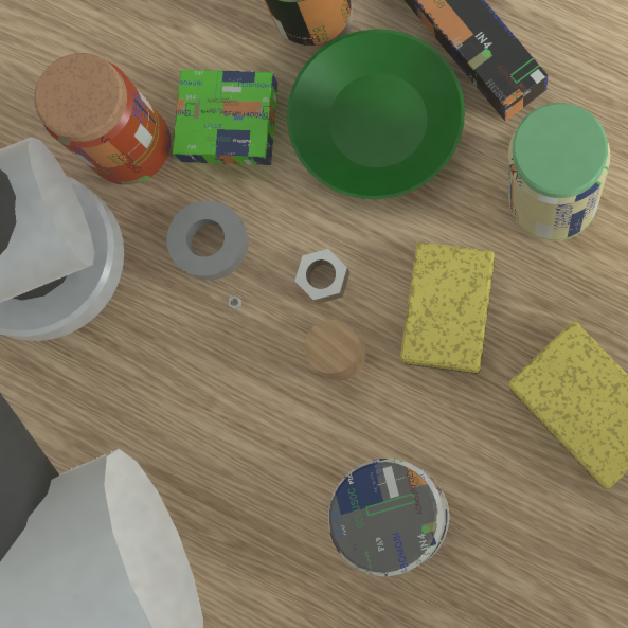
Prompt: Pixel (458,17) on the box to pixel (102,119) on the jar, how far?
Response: Approx. 12 in.

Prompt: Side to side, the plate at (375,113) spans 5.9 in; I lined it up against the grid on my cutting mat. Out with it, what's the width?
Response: 5.9 in.

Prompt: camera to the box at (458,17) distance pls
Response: Approx. 41.3 in.

